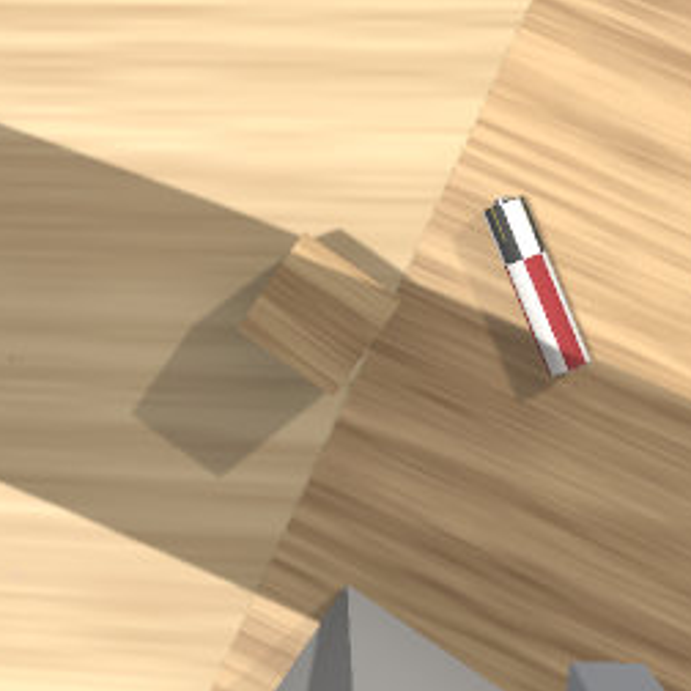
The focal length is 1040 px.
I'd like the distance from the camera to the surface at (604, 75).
266 millimeters
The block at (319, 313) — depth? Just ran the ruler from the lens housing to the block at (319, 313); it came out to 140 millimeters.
140 millimeters
